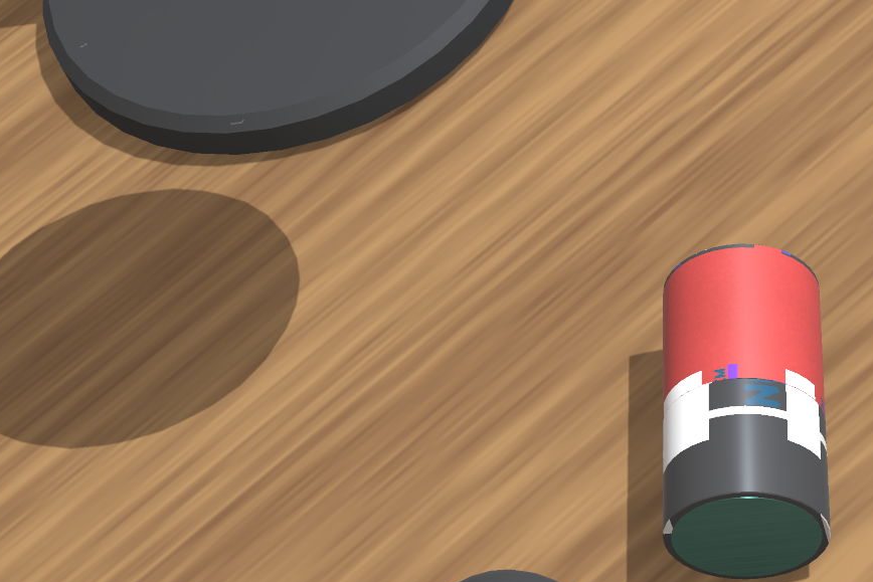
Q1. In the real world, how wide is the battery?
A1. 1.3 inches

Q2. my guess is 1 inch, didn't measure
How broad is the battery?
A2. 1.3 inches

